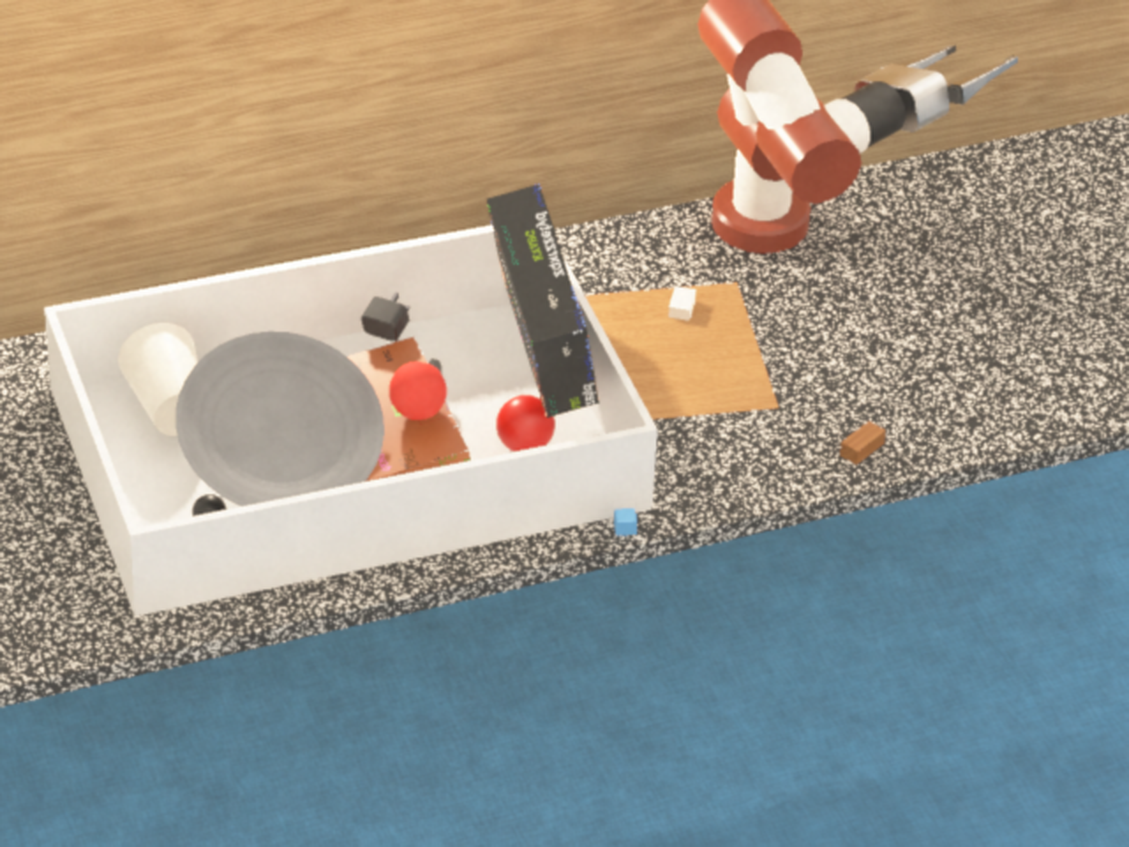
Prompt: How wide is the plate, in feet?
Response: 0.8 feet

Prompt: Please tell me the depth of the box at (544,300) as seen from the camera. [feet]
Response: 13.9 feet

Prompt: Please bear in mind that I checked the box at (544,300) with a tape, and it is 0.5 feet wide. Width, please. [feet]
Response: 0.5 feet

